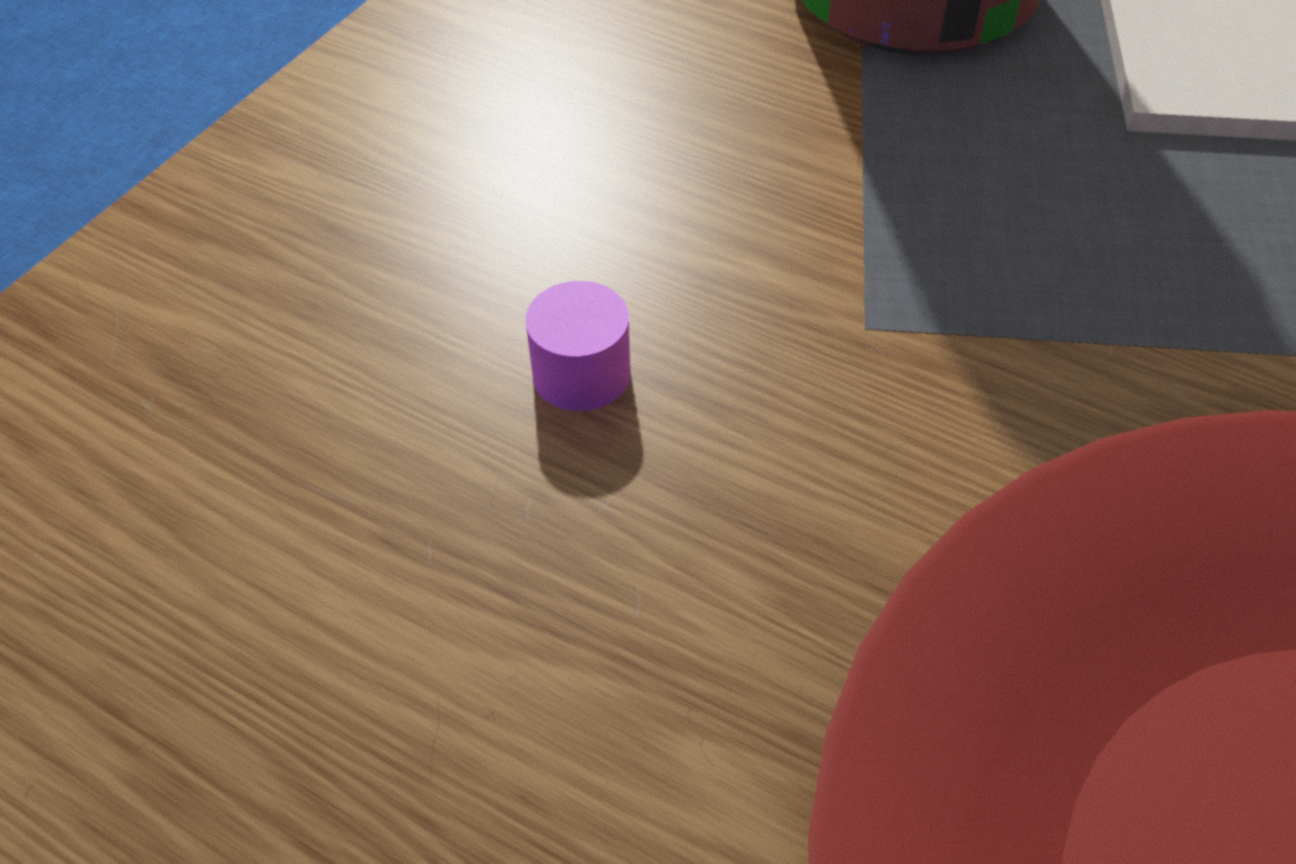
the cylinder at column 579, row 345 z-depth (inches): 12
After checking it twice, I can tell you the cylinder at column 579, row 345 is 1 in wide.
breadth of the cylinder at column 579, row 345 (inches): 1
